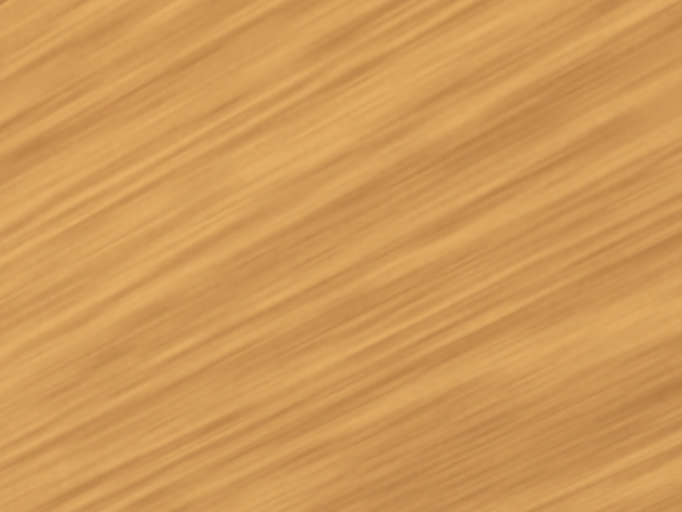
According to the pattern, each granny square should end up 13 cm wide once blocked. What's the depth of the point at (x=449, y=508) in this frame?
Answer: 20.1 cm.
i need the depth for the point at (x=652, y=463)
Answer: 20 cm.
